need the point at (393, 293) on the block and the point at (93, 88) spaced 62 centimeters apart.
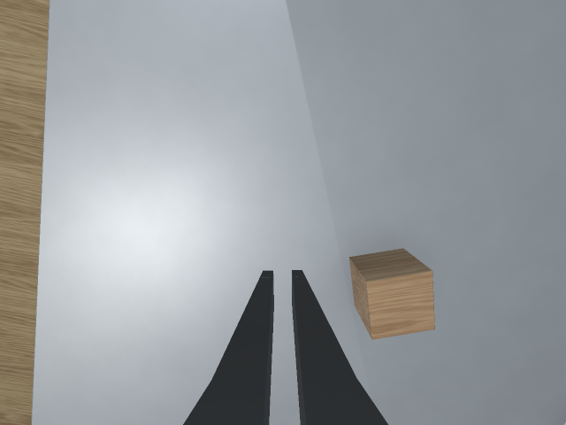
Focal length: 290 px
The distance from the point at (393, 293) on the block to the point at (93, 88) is 25.7 centimeters.
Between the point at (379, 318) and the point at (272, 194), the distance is 12 centimeters.
